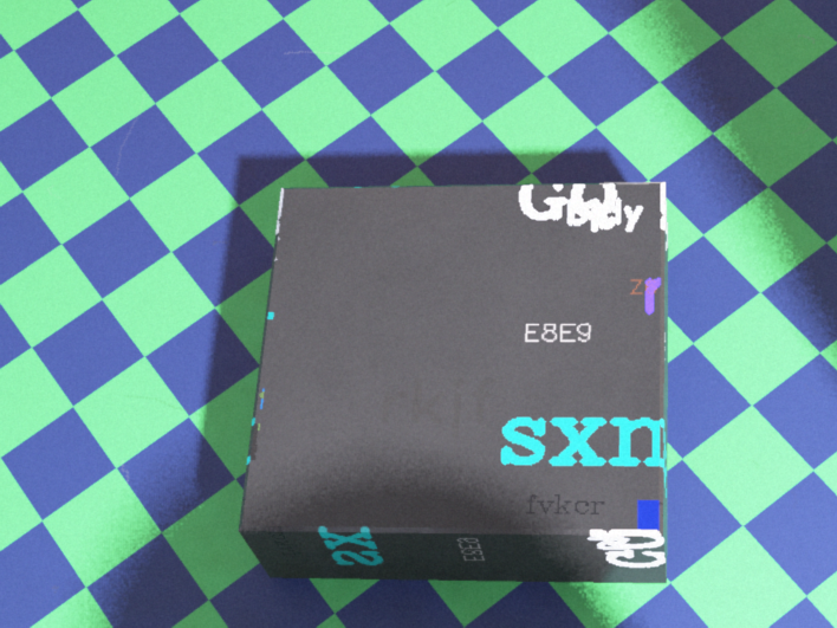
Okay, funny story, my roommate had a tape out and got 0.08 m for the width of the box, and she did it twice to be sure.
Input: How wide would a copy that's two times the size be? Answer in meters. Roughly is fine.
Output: 0.16
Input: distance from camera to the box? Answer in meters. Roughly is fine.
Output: 0.34
